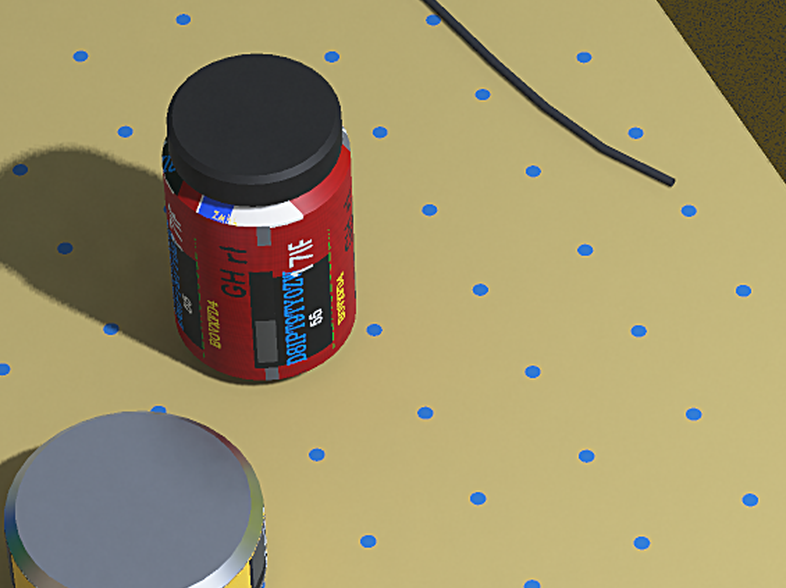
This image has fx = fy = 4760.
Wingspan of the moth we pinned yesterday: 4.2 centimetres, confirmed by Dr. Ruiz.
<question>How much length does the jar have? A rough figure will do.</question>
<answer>11 centimetres</answer>
